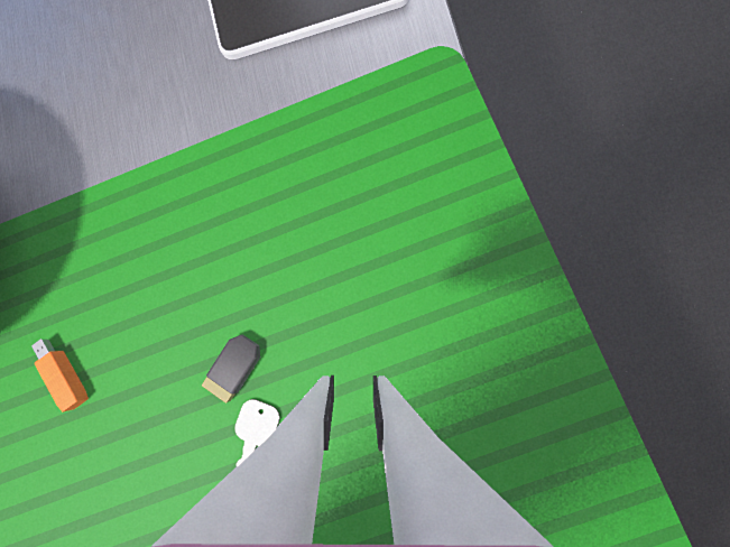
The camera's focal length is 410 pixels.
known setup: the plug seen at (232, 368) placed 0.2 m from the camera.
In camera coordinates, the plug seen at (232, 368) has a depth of 0.2 m.
